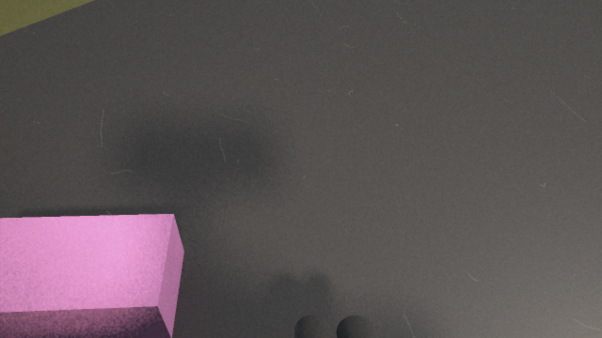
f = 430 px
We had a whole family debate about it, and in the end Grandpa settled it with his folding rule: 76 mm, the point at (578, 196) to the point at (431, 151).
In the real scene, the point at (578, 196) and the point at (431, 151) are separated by 76 mm, point to point.
